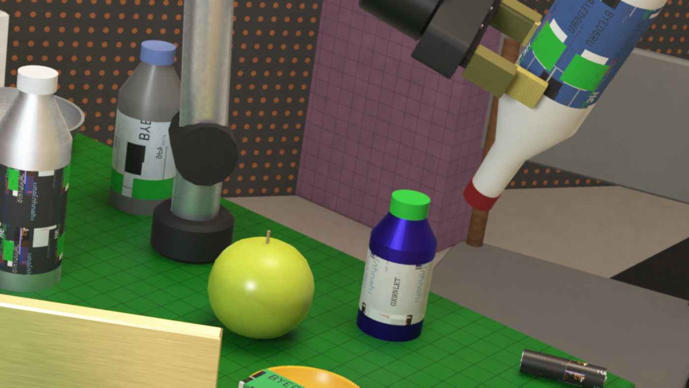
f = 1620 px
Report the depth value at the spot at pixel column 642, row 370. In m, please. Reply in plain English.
The range from the camera to the spot at pixel column 642, row 370 is 2.38 metres.
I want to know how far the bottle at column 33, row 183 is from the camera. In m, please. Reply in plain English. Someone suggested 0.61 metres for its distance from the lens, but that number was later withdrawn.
The bottle at column 33, row 183 is at a depth of 1.23 metres.
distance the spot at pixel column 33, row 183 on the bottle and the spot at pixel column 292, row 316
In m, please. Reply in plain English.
Between the spot at pixel column 33, row 183 on the bottle and the spot at pixel column 292, row 316, the distance is 0.22 metres.
